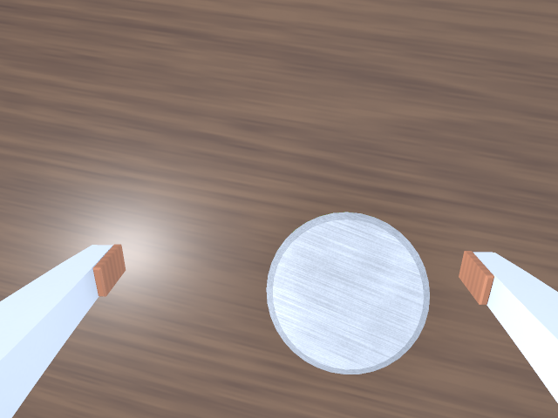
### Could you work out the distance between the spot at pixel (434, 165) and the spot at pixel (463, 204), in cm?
About 2.8cm.

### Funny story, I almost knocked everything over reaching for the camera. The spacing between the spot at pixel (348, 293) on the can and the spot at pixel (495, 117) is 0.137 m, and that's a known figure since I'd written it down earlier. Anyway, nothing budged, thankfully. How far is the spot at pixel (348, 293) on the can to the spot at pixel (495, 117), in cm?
13.7cm.

